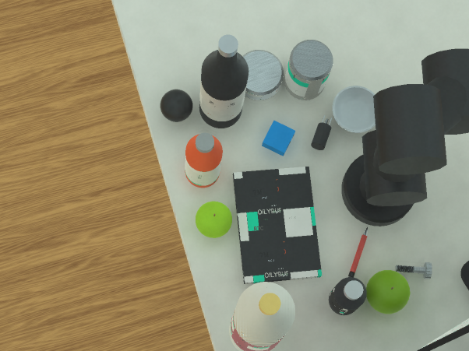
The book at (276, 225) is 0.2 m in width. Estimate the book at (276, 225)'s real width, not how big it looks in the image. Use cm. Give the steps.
Real span = 20.0 cm (your figure)
No estimate is needed, so the answer is 20.0 cm.
